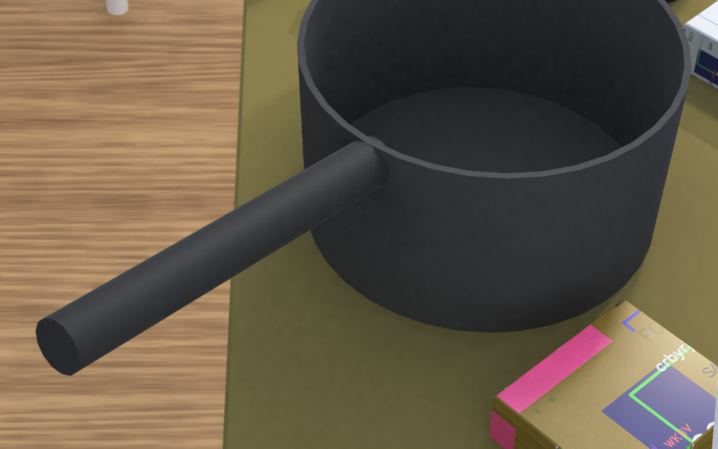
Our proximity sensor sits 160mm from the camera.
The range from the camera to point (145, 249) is 1843mm.
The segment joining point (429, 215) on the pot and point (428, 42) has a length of 159mm.
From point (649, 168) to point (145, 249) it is 1225mm.
